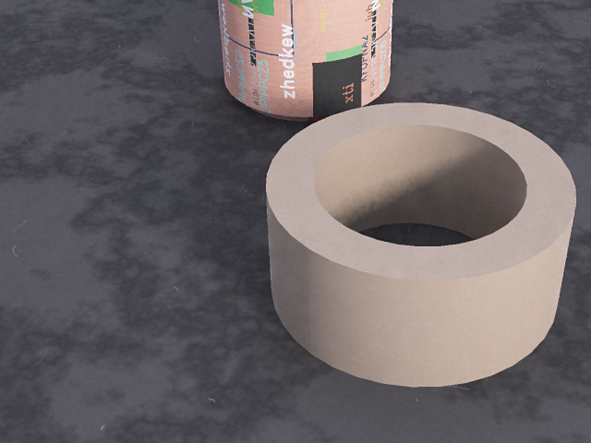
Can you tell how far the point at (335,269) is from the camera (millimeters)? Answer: 311 millimeters
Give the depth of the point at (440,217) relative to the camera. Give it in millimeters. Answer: 398 millimeters
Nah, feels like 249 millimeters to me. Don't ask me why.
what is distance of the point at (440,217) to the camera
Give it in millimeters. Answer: 398 millimeters
